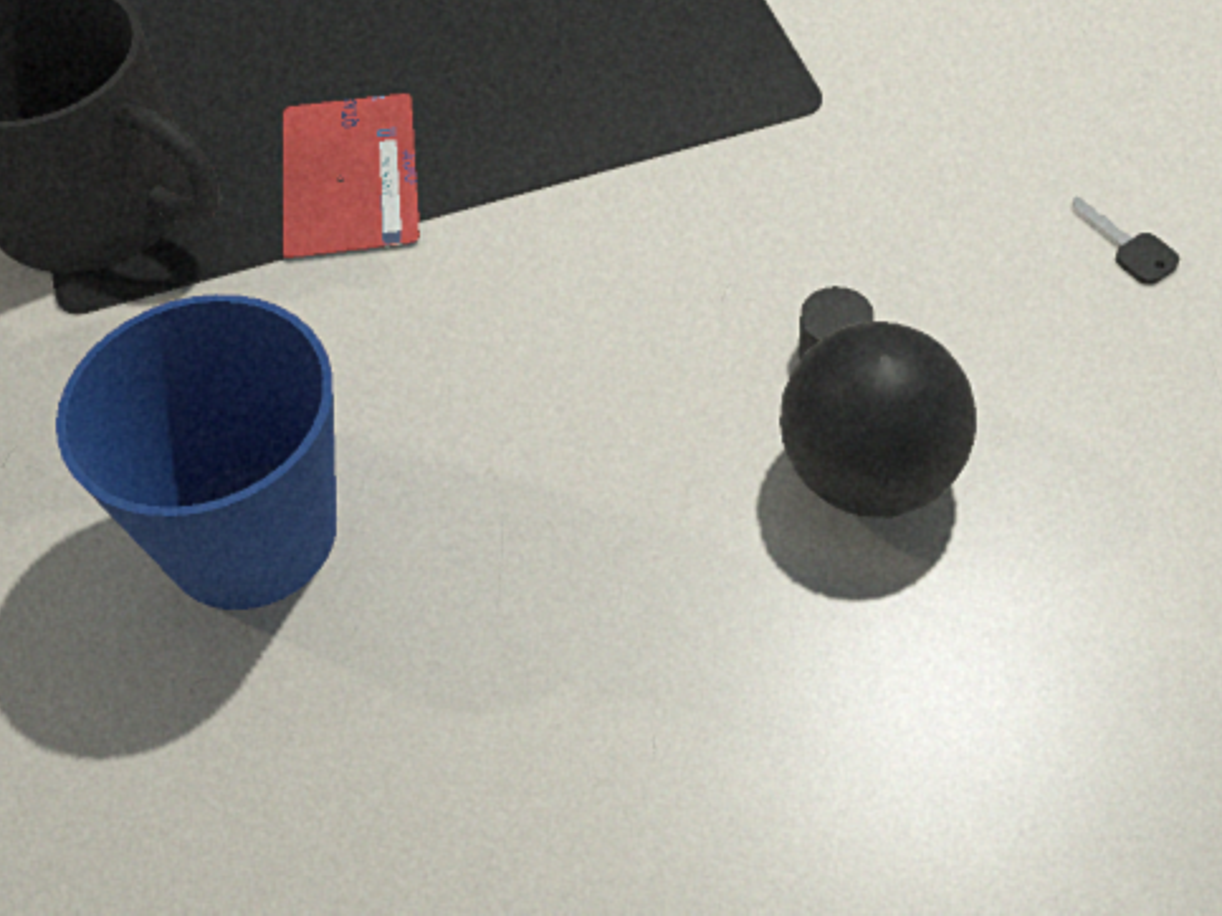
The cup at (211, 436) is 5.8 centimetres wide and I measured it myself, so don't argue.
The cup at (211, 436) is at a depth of 41.6 centimetres.
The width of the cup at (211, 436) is 5.8 centimetres.
